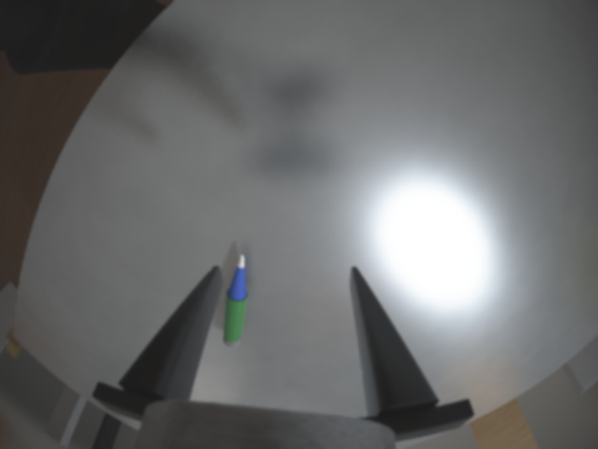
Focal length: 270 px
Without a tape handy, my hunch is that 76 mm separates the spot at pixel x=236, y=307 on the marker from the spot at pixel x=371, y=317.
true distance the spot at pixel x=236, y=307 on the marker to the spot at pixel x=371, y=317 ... 134 mm
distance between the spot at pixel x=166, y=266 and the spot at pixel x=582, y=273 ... 471 mm
